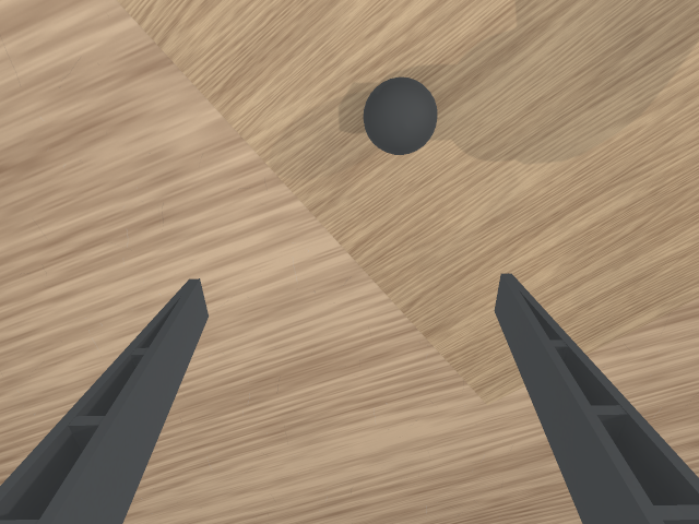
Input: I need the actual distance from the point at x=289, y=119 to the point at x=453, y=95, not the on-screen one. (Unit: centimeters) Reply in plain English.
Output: In the real scene, the point at x=289, y=119 and the point at x=453, y=95 are separated by 9.5 cm, point to point.
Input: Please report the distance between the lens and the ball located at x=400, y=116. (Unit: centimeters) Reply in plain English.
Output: The camera is separated from the ball located at x=400, y=116 by 21.9 cm.
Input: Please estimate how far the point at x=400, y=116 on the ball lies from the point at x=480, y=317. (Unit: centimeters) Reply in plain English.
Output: The 3D distance between the point at x=400, y=116 on the ball and the point at x=480, y=317 comes to 18.1 cm.
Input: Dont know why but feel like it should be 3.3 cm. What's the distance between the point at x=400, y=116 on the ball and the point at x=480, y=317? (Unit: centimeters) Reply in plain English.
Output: Measured point to point, the point at x=400, y=116 on the ball and the point at x=480, y=317 are 18.1 cm apart.
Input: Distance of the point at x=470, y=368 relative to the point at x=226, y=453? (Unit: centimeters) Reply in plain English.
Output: The distance from the point at x=226, y=453 to the point at x=470, y=368 is 23.7 cm.
